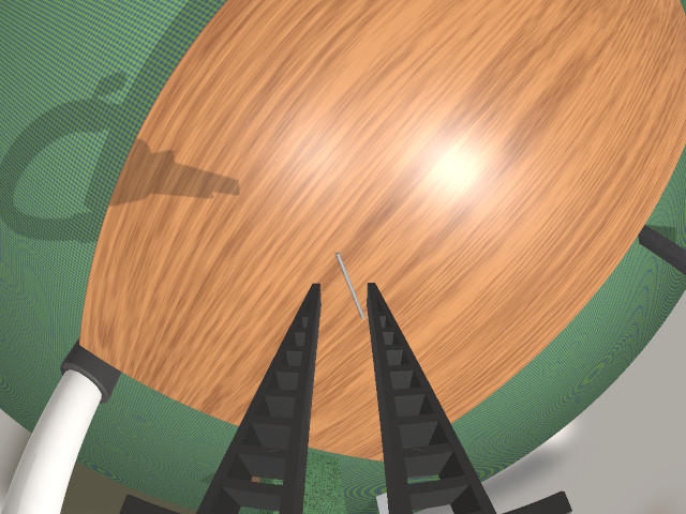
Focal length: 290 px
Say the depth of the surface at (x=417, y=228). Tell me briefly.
It's roughly 24.5 centimeters from the lens.

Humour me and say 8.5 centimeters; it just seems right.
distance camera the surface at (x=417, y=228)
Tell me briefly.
Estimated at 24.5 centimeters.

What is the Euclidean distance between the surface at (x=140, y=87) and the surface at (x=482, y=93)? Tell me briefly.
Estimated: 93.9 centimeters.

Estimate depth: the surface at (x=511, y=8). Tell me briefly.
Looks like 15.5 centimeters.

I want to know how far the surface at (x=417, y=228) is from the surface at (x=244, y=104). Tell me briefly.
Roughly 17.2 centimeters.

